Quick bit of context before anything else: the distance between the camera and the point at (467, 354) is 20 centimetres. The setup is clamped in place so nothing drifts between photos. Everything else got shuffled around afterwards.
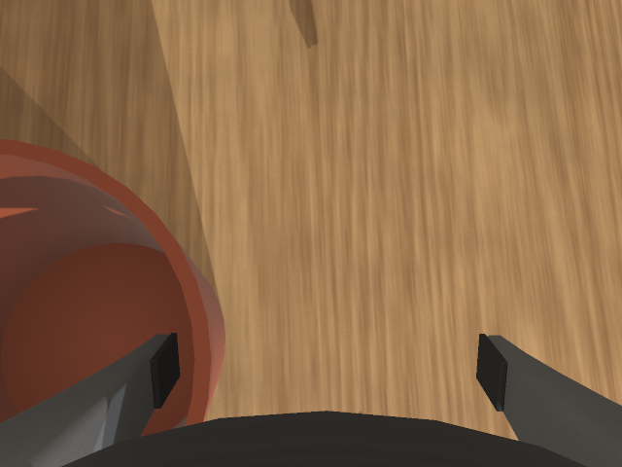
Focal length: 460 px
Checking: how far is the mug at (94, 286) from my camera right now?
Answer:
17.8 centimetres
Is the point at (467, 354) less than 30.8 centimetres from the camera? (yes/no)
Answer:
yes
